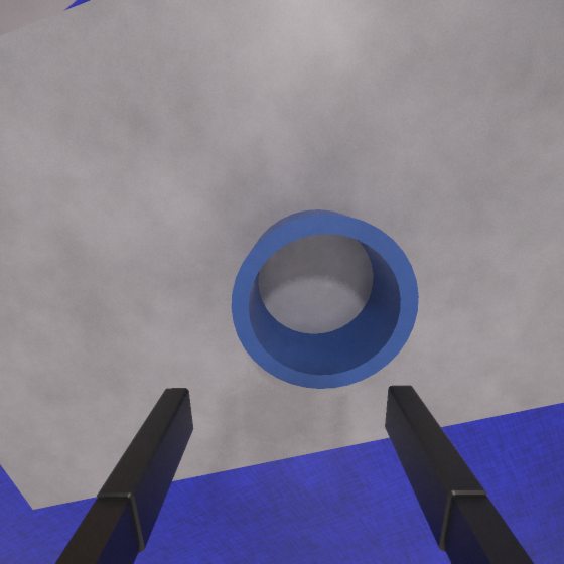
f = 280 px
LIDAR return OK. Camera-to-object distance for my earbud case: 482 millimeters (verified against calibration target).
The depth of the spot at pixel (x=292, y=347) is 175 millimeters.
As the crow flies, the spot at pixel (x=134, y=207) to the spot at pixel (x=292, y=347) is 131 millimeters.
